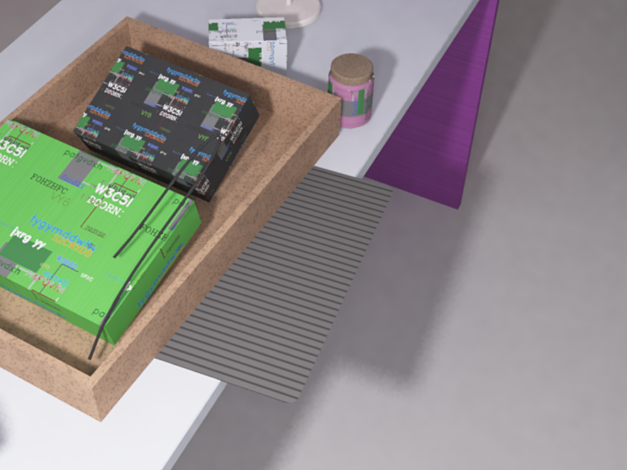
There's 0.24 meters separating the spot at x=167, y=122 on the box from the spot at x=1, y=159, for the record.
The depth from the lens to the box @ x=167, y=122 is 1.46 meters.
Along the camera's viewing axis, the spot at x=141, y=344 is 1.24 meters out.
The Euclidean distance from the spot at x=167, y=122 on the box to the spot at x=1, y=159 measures 0.24 meters.
